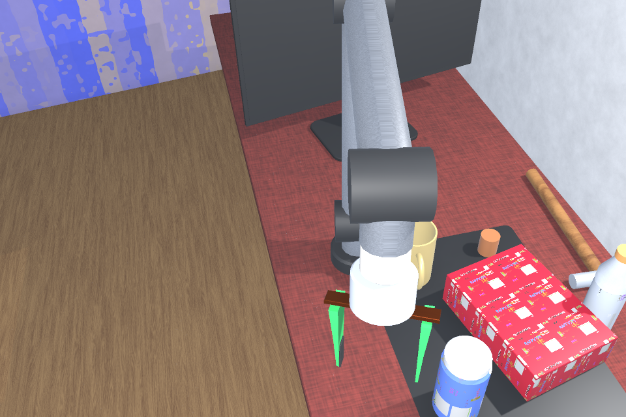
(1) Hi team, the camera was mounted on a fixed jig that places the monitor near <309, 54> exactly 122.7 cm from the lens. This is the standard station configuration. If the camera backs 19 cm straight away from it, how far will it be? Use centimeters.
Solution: Going by the figure you gave, it's 141.7 cm.
